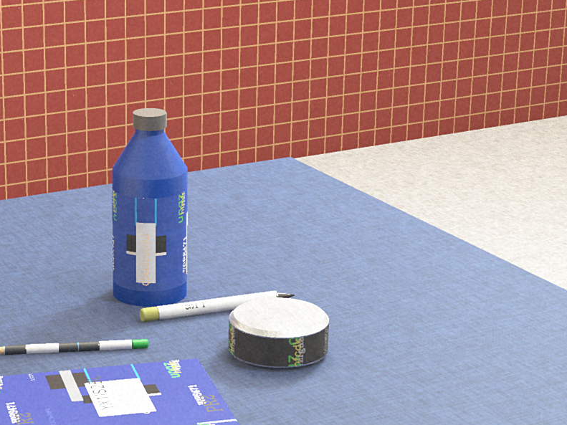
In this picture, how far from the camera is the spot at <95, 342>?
1.47 metres
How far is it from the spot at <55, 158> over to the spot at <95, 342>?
3.04 metres
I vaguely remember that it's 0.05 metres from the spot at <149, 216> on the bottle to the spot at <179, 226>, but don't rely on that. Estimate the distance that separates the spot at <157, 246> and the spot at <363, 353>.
0.22 metres
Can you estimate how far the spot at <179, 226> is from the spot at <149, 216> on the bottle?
0.03 metres
